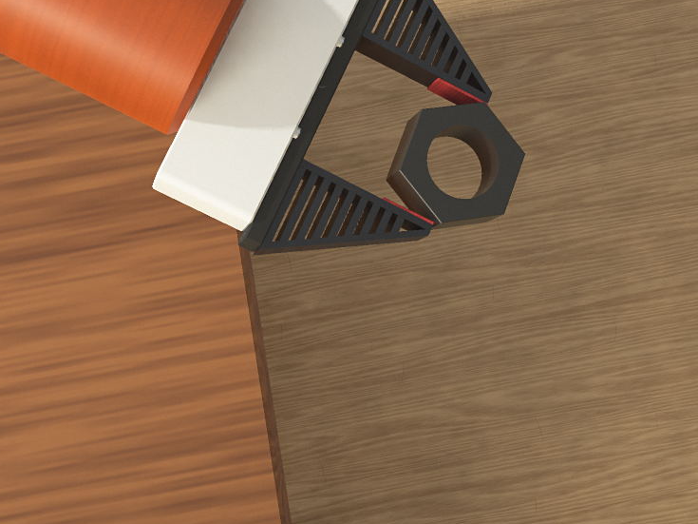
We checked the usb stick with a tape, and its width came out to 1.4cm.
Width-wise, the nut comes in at 4.2cm.
